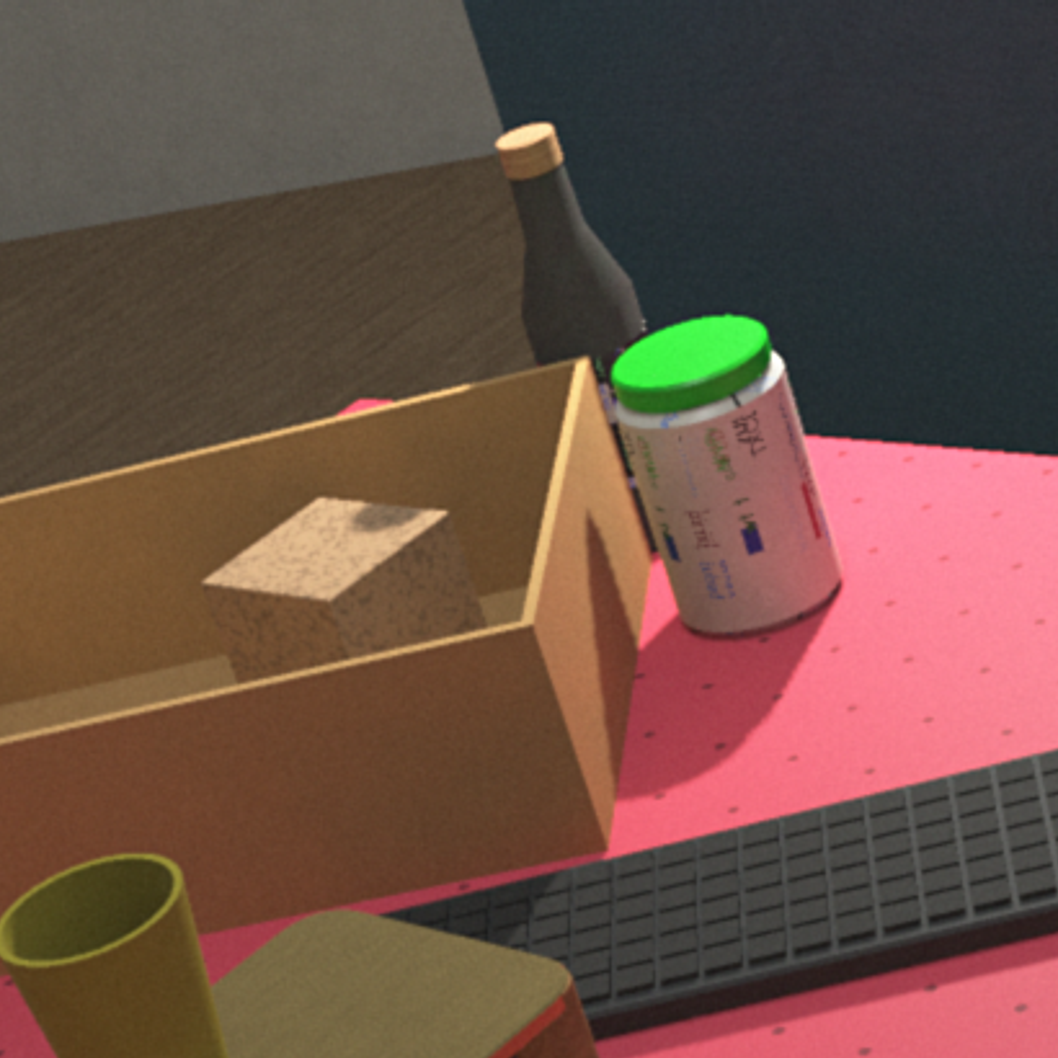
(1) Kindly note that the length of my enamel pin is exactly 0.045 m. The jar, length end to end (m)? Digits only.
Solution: 0.16
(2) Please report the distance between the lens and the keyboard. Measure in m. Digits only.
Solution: 1.58
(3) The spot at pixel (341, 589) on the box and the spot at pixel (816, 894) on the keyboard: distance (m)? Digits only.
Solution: 0.34
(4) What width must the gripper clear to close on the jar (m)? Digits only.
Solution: 0.08
